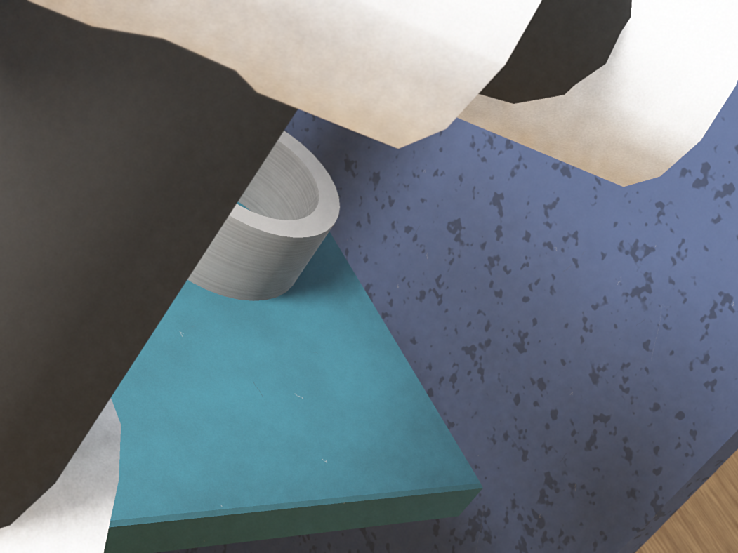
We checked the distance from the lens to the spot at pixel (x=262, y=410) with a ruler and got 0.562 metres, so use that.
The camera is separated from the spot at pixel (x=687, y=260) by 0.676 metres.
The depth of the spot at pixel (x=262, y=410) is 0.562 metres.
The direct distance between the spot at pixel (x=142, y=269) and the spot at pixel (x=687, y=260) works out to 0.443 metres.
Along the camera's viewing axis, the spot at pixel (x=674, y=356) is 0.68 metres out.
